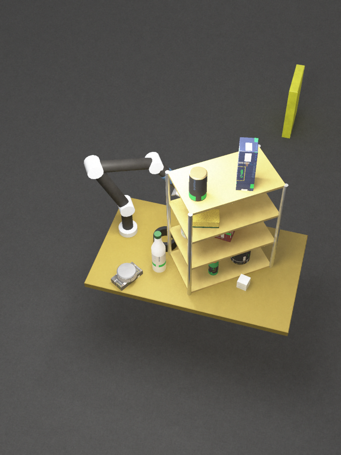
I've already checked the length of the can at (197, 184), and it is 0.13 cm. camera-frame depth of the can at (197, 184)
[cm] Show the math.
0.13 cm can't be right, so I'll go by the picture.
Real size ≈ 13.0 cm
Edge pixels: (198, 166), (198, 201)
Size in pixels = 201 − 166 = 35 px
Focal length ≈ 620 px
Distance from the camera = focal length × real size / size in pixels = 620 × 13.0 / 35 = 230.3 cm
